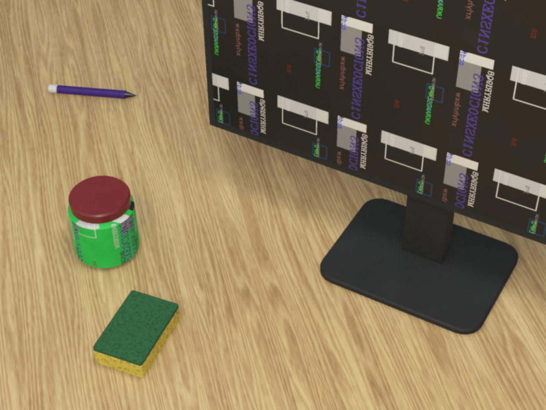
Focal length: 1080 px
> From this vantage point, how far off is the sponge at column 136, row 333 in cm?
~127.7 cm
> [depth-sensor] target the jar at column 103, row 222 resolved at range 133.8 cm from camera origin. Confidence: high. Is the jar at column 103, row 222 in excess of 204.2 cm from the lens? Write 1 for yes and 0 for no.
0
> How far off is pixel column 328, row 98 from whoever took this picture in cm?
~129 cm
